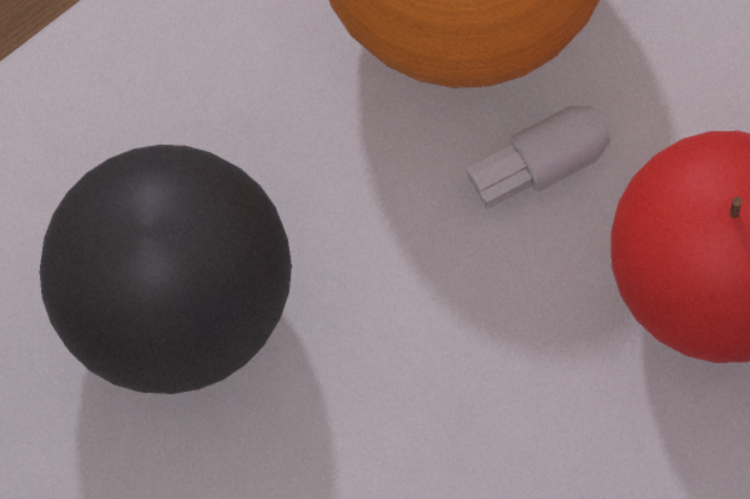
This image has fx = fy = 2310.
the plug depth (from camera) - 65 cm
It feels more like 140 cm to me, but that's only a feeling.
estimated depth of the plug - 65 cm
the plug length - 4 cm
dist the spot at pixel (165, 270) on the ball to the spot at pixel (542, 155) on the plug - 12 cm
